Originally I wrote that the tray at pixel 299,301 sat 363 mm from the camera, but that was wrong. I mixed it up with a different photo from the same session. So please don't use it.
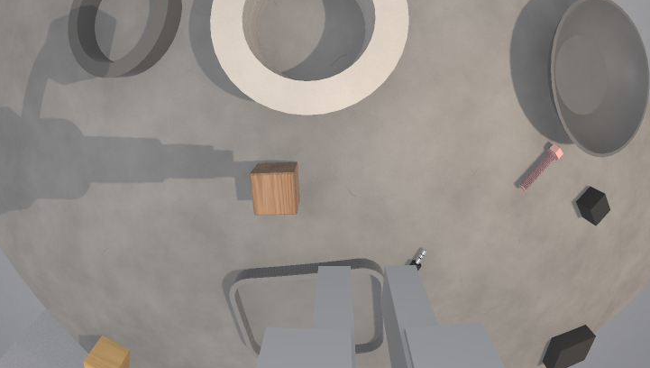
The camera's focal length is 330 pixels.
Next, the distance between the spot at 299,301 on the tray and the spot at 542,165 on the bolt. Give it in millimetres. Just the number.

243

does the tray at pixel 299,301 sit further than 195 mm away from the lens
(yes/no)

Yes

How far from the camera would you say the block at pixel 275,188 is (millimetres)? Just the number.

216

